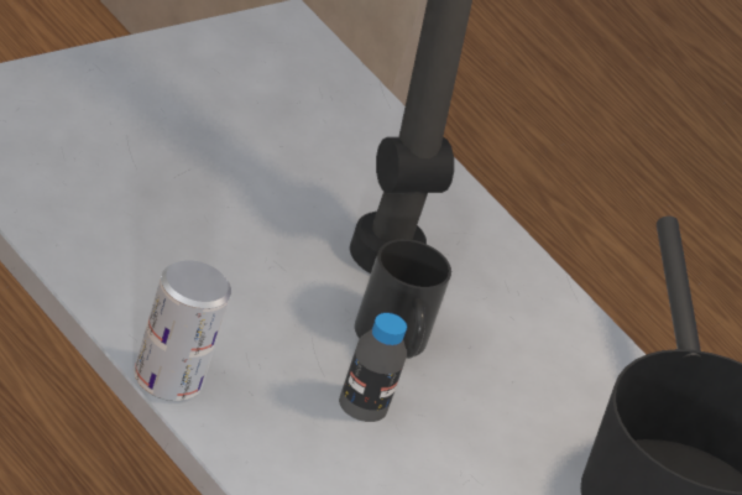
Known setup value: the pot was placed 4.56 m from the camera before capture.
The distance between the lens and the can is 4.32 m.
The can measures 0.07 m across.
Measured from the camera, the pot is 4.56 m away.
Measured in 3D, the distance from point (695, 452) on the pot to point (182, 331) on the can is 0.61 m.
